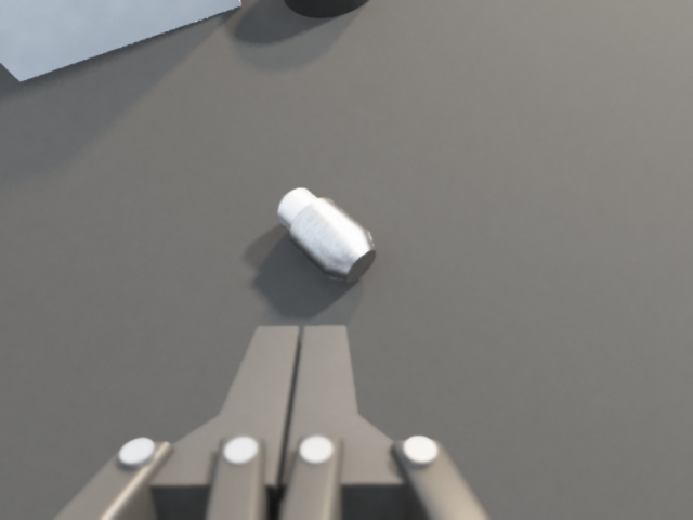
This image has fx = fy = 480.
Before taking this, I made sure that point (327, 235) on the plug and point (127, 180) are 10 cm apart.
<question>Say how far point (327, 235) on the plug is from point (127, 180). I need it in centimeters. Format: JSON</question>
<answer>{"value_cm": 10}</answer>
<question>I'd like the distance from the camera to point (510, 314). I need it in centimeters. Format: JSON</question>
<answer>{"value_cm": 15}</answer>
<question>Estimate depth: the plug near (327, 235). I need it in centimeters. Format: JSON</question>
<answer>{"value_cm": 15}</answer>
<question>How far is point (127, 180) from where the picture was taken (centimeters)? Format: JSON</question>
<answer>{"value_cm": 19.8}</answer>
